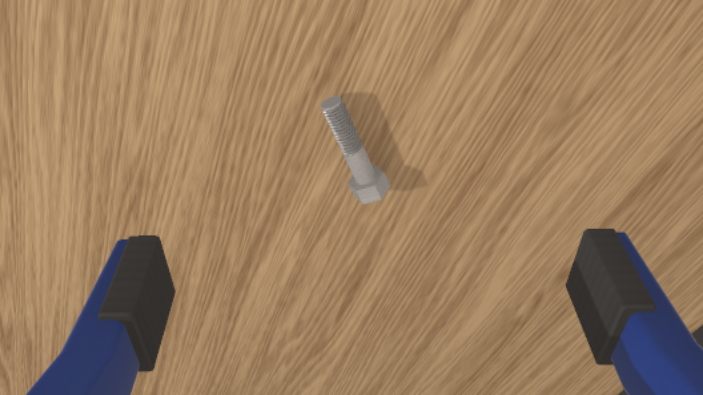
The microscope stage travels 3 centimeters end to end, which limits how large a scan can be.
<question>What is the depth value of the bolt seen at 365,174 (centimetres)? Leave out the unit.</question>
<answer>26.2</answer>
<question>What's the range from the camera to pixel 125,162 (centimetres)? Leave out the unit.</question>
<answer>27.8</answer>
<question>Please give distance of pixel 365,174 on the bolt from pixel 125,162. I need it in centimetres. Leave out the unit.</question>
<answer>11.6</answer>
